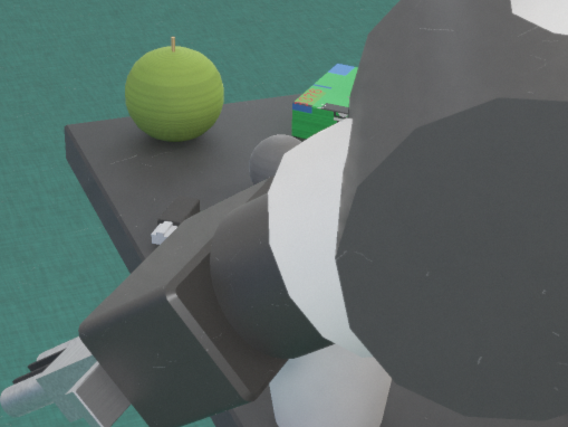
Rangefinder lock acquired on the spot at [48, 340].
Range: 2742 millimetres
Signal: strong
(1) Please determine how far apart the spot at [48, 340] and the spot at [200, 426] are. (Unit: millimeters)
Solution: 391 millimetres
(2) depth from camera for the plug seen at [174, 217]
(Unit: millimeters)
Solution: 1050 millimetres
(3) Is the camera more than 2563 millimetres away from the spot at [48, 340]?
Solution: yep
